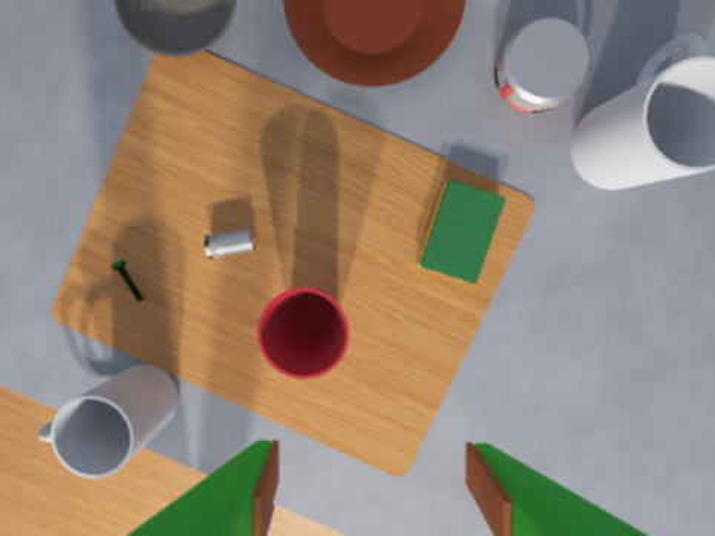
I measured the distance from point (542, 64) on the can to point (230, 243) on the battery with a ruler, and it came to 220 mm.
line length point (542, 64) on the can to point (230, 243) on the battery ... 220 mm
